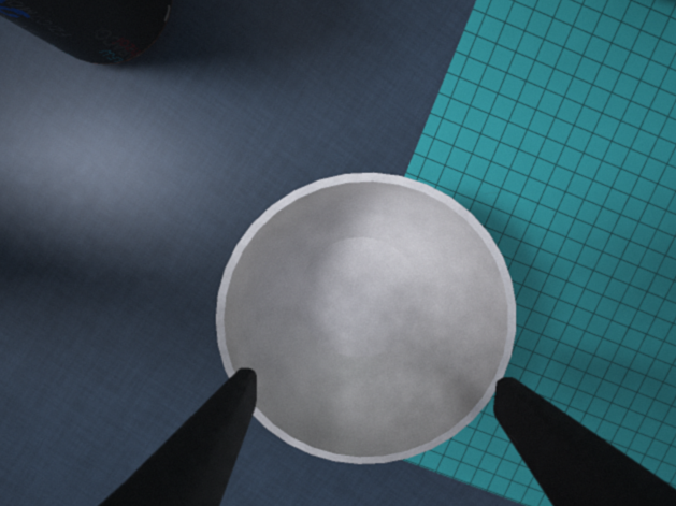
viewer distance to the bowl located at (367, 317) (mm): 176
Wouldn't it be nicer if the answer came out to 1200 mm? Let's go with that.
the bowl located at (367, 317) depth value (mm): 176
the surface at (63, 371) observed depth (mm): 185
